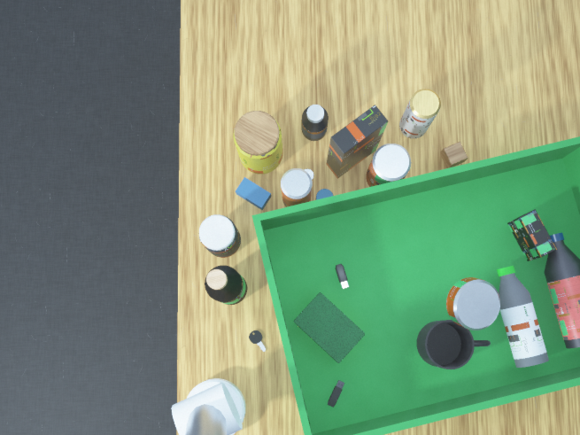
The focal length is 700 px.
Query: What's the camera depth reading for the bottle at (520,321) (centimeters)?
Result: 120.4 centimetres.
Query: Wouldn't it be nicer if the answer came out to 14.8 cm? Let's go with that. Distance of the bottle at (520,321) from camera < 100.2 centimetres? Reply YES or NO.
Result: NO.
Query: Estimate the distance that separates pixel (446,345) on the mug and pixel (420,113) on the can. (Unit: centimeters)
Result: 41.5 centimetres.
